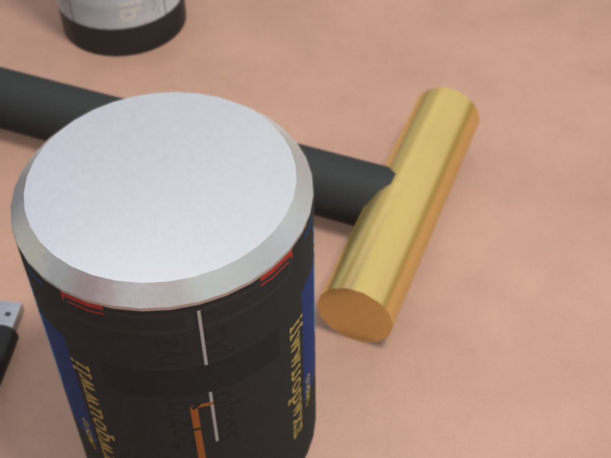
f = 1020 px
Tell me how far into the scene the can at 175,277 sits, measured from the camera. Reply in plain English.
0.227 m or so.

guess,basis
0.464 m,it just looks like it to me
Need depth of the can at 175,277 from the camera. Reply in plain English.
Looks like 0.227 m.

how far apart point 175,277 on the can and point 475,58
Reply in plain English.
About 0.267 m apart.

